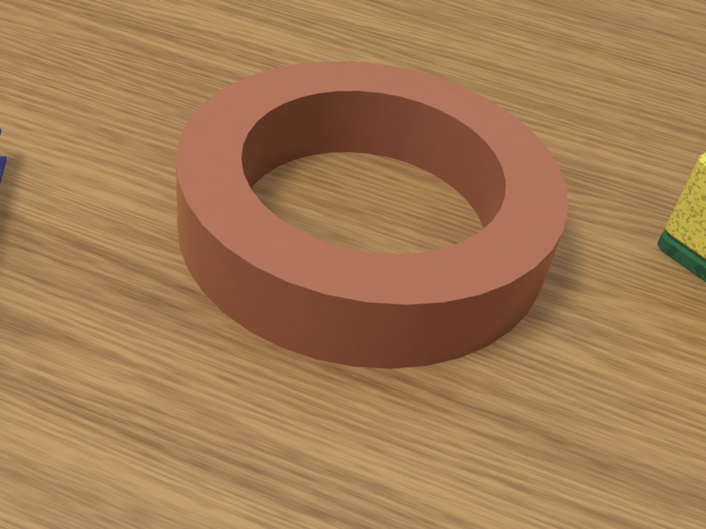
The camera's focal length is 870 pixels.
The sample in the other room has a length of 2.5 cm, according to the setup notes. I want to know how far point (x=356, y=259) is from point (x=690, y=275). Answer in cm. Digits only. 11.4
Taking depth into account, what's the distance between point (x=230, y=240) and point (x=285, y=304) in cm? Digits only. 2.1
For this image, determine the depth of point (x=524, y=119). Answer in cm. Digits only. 32
